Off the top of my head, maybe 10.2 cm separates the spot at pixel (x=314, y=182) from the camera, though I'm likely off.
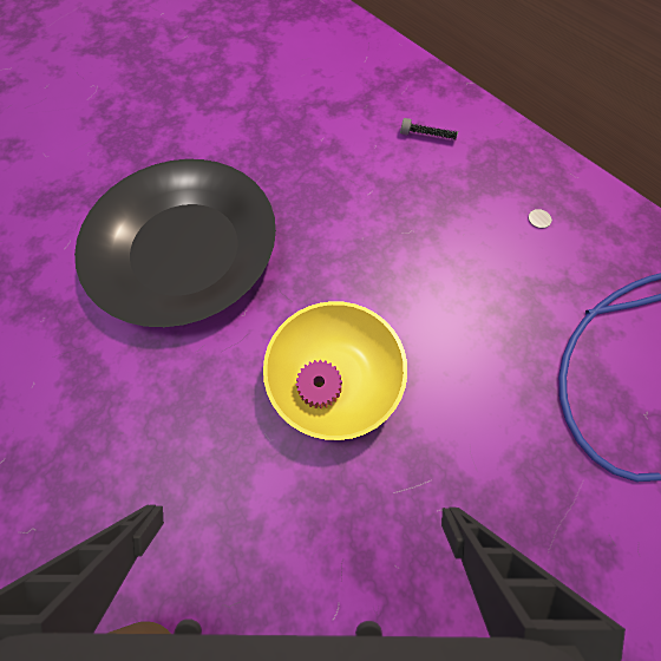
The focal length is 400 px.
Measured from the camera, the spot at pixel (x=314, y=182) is 41.1 cm away.
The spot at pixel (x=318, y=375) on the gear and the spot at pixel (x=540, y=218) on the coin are 26.5 cm apart.
